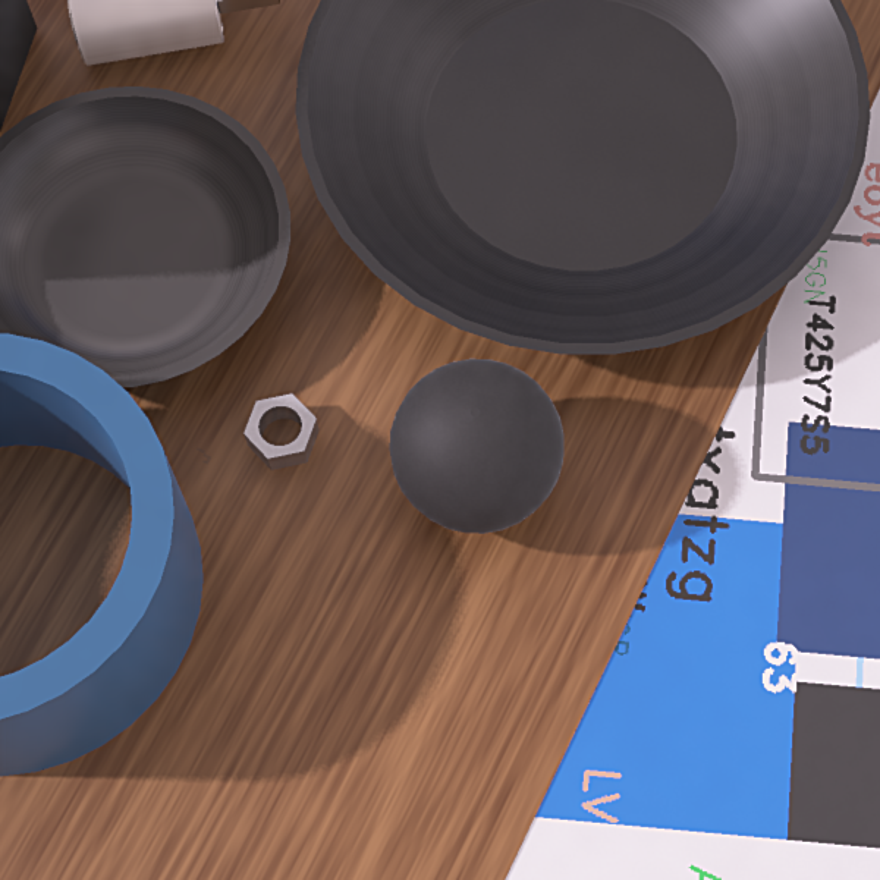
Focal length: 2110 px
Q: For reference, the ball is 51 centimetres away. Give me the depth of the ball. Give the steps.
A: Depth ≈ 51.0 cm (from the question)
Answer: 51.0 cm
